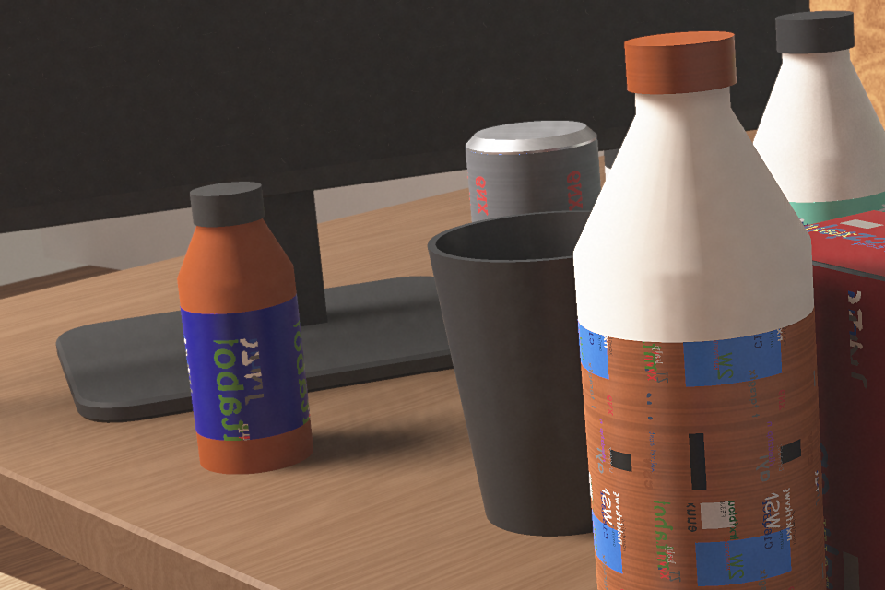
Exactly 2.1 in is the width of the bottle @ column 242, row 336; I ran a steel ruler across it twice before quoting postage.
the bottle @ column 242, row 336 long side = 5.3 in
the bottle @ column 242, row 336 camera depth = 33.5 in
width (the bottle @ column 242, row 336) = 2.1 in
